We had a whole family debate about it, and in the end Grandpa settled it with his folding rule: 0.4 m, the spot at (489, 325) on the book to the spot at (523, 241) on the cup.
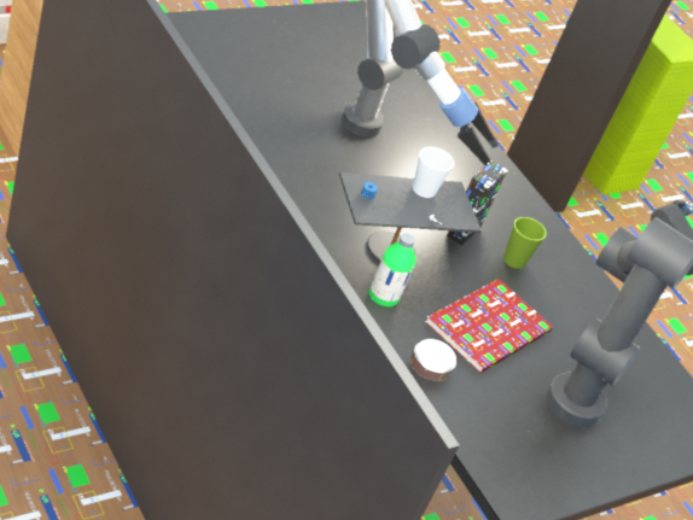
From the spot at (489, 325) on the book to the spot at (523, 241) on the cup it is 0.4 m.
